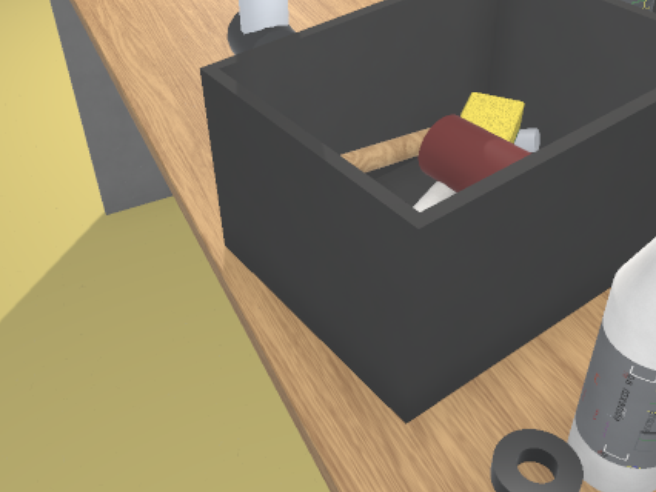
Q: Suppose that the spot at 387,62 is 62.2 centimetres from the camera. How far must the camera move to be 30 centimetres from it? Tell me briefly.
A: Going by the figure you gave, it's 32.2 centimetres.
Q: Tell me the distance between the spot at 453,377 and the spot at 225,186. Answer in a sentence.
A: The segment joining the spot at 453,377 and the spot at 225,186 has a length of 21.2 centimetres.
